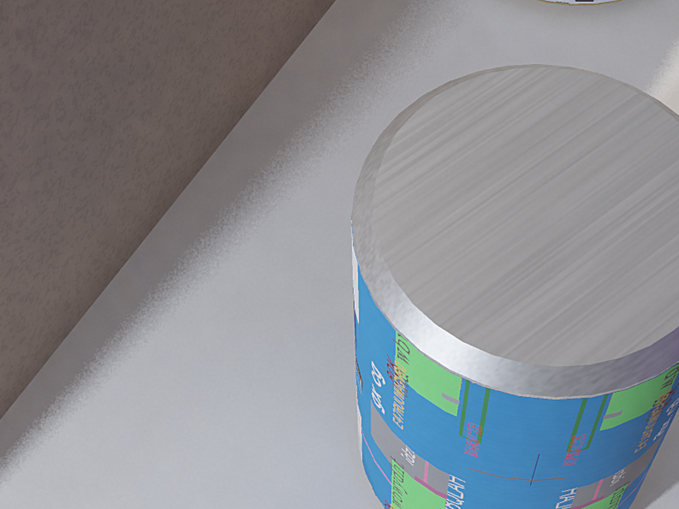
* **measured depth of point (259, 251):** 0.372 meters.
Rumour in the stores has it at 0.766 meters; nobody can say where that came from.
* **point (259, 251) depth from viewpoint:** 0.372 meters.
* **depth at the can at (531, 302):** 0.237 meters.
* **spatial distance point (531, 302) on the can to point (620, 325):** 0.016 meters.
